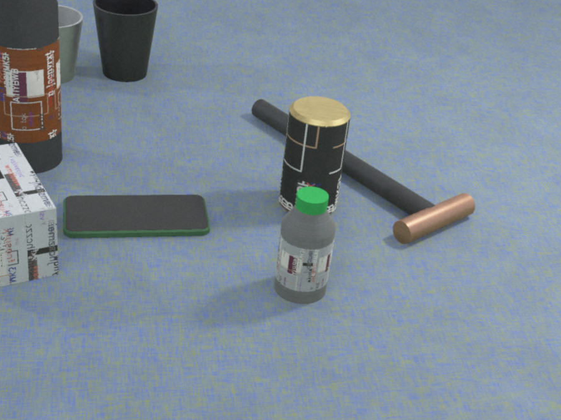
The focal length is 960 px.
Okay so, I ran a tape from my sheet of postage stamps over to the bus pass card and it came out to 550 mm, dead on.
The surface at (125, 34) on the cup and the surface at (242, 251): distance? around 411 mm
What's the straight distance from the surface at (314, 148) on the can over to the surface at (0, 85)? around 339 mm
